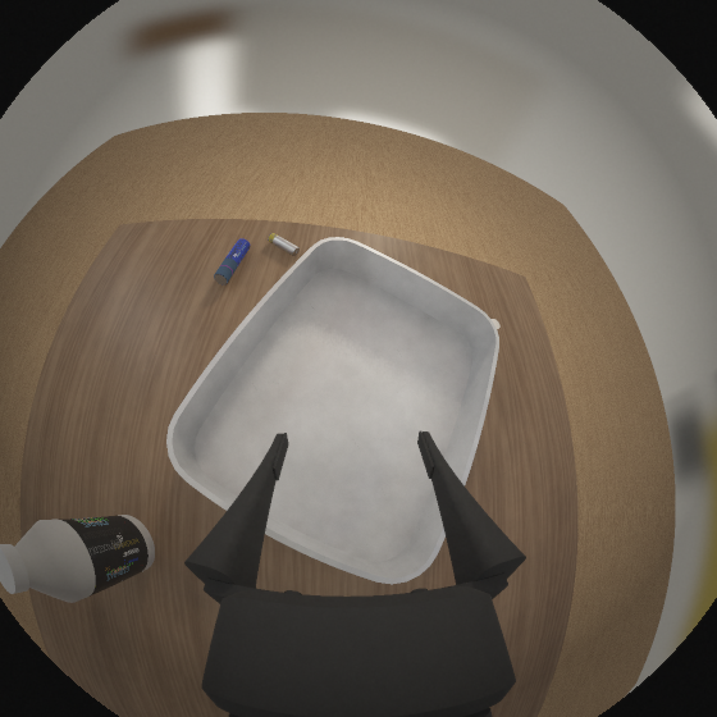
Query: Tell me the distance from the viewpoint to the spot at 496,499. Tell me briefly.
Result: The spot at 496,499 is at a depth of 25.7 cm.
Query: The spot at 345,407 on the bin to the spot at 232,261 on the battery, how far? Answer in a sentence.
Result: The distance from the spot at 345,407 on the bin to the spot at 232,261 on the battery is 22.8 cm.
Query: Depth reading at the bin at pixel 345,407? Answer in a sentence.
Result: In camera coordinates, the bin at pixel 345,407 has a depth of 26.9 cm.
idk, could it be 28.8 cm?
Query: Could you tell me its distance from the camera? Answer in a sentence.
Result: Measured from the camera, the bin at pixel 345,407 is 26.9 cm away.
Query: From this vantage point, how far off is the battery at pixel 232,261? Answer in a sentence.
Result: In camera coordinates, the battery at pixel 232,261 has a depth of 29.9 cm.
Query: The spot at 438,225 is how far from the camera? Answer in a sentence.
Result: The camera is separated from the spot at 438,225 by 187.7 cm.
